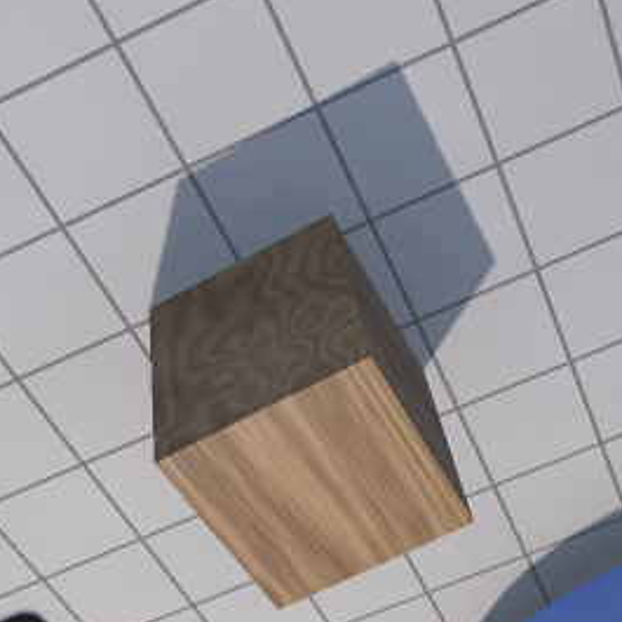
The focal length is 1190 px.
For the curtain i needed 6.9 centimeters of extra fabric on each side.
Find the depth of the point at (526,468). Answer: 32.7 centimeters
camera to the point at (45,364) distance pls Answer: 28.9 centimeters
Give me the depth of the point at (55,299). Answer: 27.9 centimeters
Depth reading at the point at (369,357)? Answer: 22.9 centimeters
